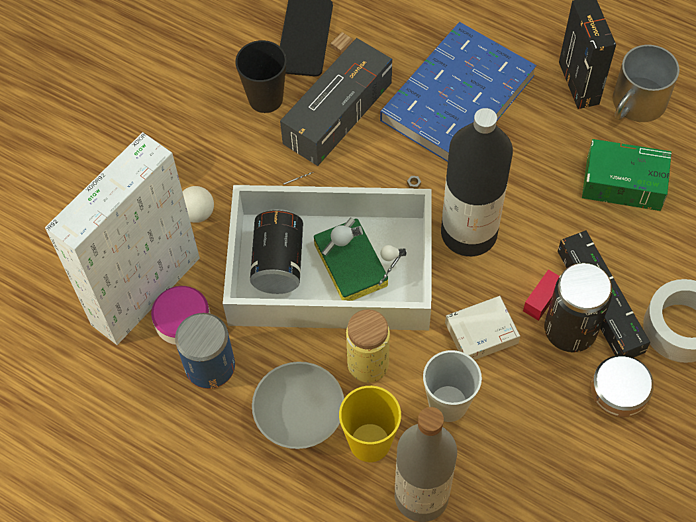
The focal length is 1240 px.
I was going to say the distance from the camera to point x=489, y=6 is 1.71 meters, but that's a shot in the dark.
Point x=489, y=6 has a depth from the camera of 2.13 meters.
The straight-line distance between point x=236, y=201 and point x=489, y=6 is 0.6 meters.
